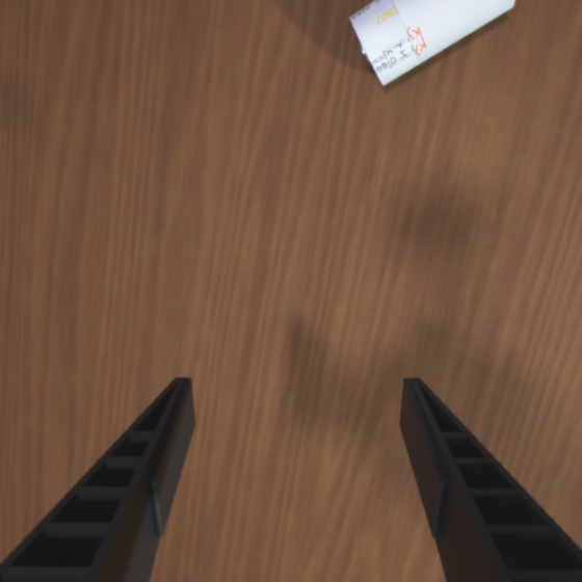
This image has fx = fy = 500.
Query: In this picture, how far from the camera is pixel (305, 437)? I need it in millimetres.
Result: 286 millimetres
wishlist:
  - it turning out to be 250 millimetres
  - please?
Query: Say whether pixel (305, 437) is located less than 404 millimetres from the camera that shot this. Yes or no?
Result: yes
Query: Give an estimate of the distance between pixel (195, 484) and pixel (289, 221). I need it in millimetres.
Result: 177 millimetres
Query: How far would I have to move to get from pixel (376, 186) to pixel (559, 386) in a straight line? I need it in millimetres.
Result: 131 millimetres
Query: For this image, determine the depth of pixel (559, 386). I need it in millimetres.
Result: 239 millimetres
